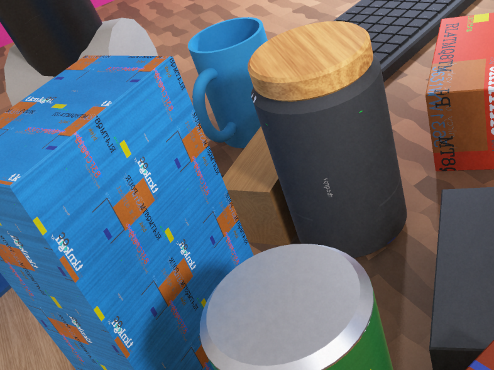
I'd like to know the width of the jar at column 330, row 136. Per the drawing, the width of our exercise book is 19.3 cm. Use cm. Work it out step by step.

Depth ≈ 36.5 cm
Opposite edges: (272, 160), (390, 121)
Span in the image = √((390 - 272)² + (160 - 121)²) = 124 px
Focal length ≈ 600 px
Actual span = depth × span in the image / focal length = 36.5 × 124 / 600 = 7.5 cm
